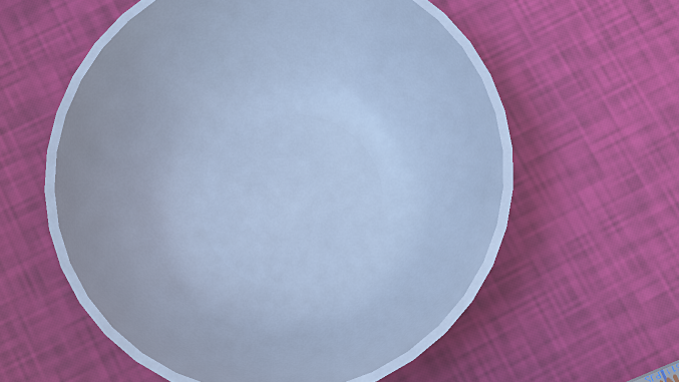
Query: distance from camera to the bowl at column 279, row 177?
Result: 19.7 inches.
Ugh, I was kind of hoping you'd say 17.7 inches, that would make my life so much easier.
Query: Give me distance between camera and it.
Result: 19.7 inches.
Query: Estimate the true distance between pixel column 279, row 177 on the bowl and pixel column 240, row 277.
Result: 1.4 inches.
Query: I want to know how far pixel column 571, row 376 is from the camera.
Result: 18.9 inches.
